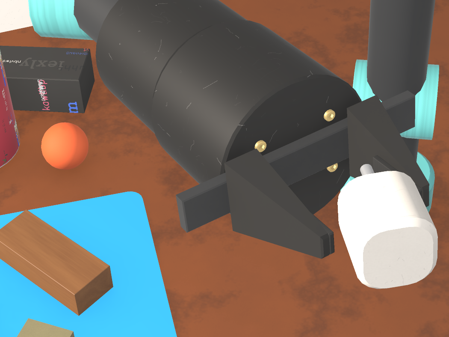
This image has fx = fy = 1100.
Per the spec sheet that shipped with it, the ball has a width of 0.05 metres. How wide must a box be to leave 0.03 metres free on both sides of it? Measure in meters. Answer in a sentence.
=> That would be 0.11 metres.
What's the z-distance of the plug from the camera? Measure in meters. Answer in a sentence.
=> Relative to the camera, the plug sits at a depth of 0.51 metres.
